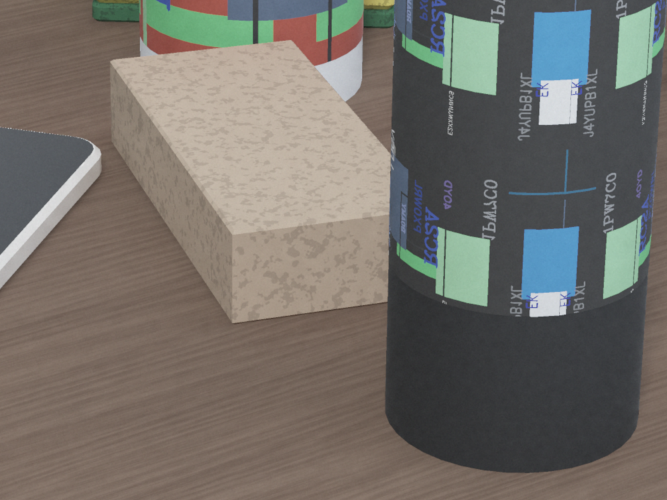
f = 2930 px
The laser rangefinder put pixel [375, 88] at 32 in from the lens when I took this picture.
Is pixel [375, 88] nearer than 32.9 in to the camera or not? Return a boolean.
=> True
